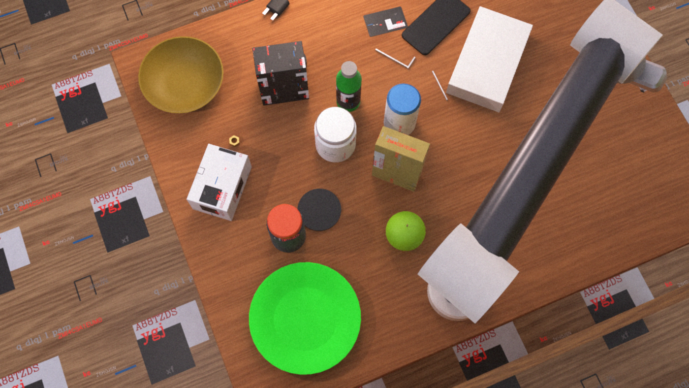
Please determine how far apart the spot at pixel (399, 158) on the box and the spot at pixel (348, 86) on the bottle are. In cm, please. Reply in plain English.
Just about 18.9 centimetres.
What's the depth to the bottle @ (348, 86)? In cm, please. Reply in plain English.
The camera is 149.2 centimetres from the bottle @ (348, 86).
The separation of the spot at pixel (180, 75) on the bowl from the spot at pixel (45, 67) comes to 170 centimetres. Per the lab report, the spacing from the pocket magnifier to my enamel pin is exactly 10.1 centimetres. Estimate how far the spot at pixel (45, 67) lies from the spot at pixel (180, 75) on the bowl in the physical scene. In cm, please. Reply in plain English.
170 centimetres
